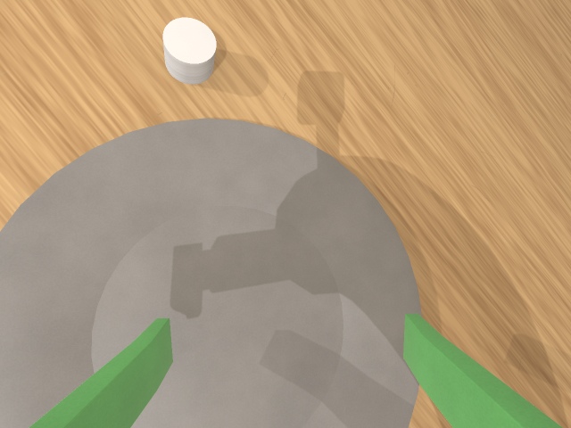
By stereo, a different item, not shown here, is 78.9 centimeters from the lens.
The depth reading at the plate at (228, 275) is 20 centimeters.
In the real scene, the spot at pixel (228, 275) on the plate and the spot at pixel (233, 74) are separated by 14 centimeters, point to point.
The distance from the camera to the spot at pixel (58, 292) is 16.8 centimeters.
